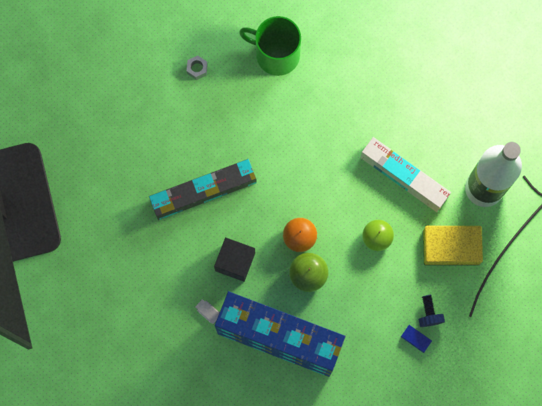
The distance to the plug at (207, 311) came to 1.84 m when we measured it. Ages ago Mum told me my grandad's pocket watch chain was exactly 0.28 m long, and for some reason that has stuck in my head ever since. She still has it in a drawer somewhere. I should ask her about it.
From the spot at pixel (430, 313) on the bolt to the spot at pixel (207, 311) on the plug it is 0.31 m.
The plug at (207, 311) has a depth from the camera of 1.84 m.
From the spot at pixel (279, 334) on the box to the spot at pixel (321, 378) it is 0.13 m.
